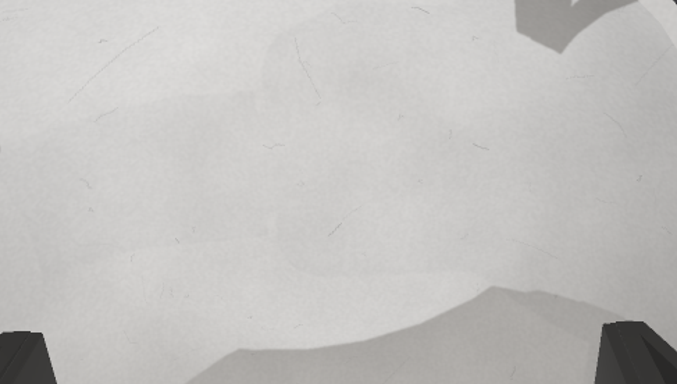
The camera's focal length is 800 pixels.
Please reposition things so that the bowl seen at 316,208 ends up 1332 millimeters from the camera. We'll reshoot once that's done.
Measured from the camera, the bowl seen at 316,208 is 150 millimeters away.
